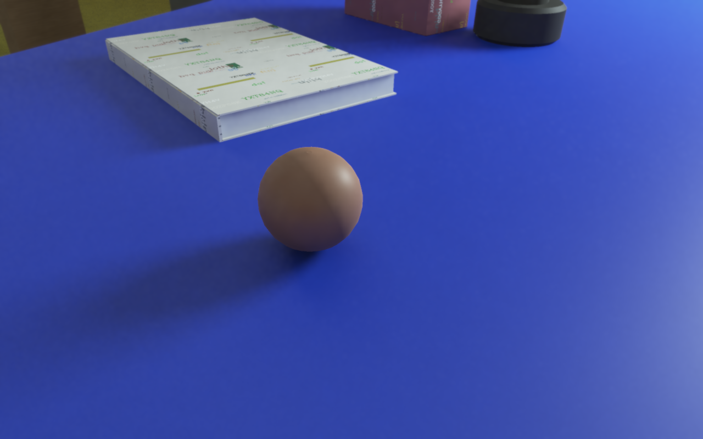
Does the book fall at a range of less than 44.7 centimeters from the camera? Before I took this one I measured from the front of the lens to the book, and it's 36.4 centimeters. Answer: yes
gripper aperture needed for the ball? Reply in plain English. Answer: 4.1 centimeters
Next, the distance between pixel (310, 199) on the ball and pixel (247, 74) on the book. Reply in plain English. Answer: 20.1 centimeters
